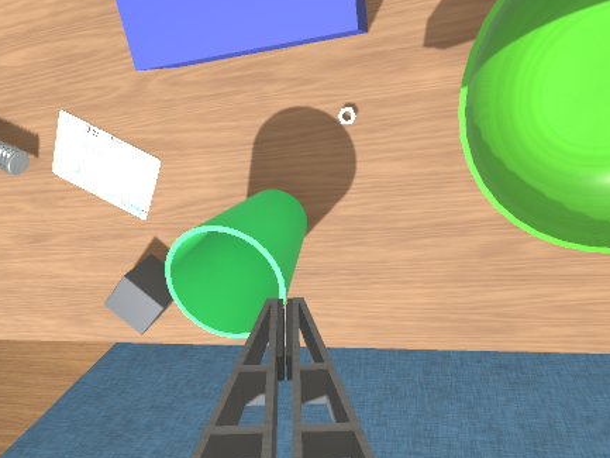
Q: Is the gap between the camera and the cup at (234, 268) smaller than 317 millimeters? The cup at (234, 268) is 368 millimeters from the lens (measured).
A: No
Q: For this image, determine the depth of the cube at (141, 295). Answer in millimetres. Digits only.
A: 412
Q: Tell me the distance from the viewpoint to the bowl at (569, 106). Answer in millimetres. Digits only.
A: 306
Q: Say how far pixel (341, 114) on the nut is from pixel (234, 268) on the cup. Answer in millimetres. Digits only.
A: 159
